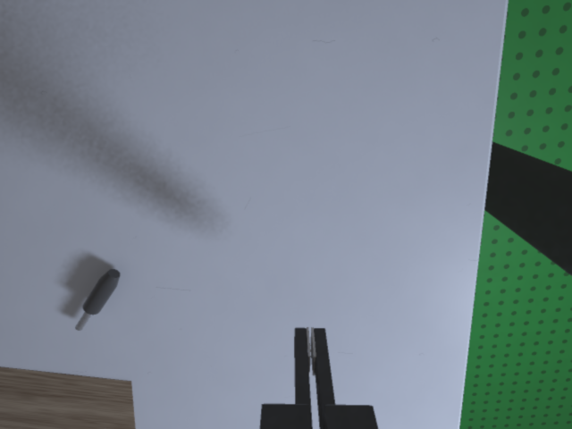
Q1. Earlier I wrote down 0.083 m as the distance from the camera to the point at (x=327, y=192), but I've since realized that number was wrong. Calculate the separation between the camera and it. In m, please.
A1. 0.159 m.

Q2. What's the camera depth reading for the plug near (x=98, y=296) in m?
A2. 0.174 m.

